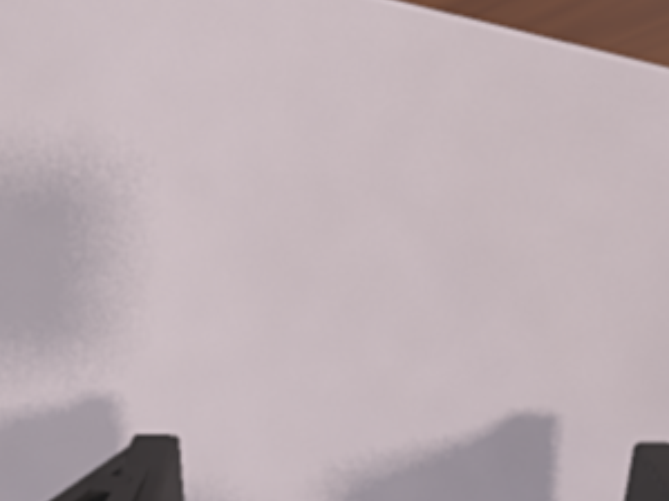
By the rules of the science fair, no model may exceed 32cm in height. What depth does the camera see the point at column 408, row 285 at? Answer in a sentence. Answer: The point at column 408, row 285 is at a depth of 12.6cm.
